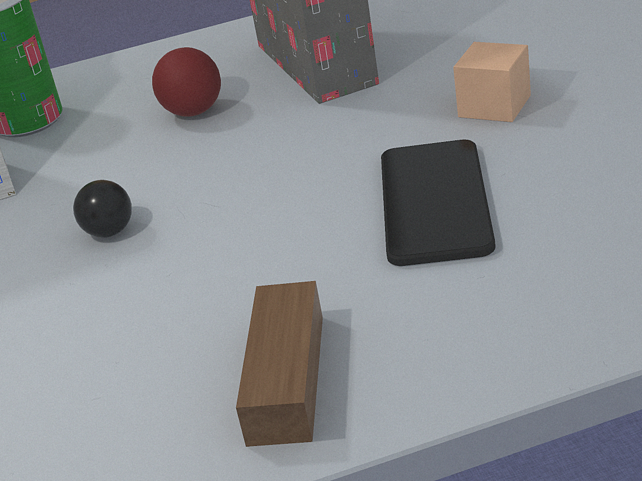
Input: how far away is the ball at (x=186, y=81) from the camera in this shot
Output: ~95.8 centimetres
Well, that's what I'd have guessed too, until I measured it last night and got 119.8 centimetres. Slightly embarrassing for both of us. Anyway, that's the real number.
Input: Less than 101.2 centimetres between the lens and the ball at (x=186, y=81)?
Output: no
